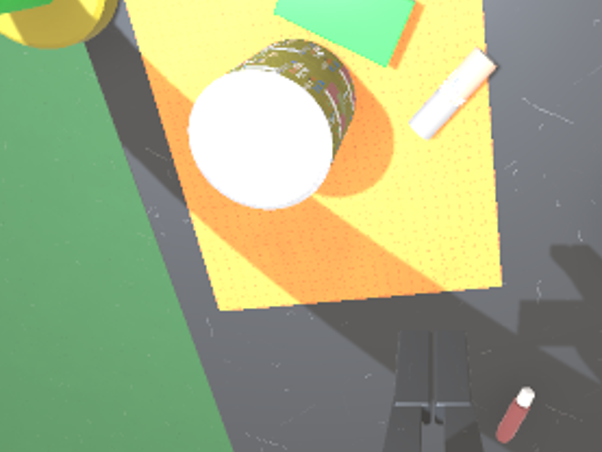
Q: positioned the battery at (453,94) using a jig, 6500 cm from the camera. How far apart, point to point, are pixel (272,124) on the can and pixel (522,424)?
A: 35.3 cm
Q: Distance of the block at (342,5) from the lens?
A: 37.3 cm
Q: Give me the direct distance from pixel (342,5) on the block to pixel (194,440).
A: 170.9 cm
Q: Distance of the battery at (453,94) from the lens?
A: About 38.5 cm, going by the photo. Is 6500 cm a typo?
